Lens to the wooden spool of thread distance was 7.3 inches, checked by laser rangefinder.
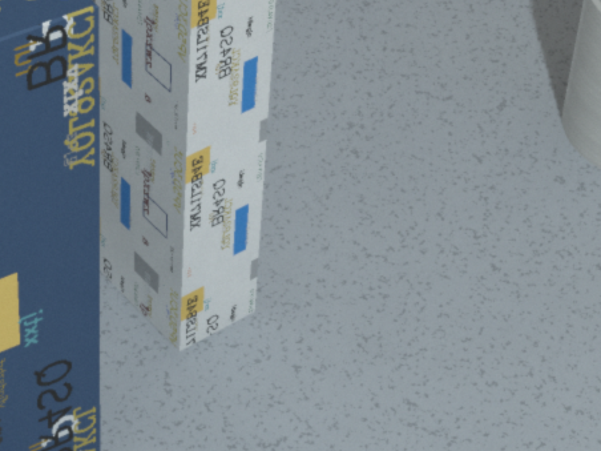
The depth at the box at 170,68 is 31.2 inches.
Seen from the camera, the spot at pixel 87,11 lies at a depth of 26.9 inches.
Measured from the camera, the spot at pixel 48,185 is 28.5 inches away.
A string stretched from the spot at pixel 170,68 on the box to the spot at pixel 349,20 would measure 10.4 inches.
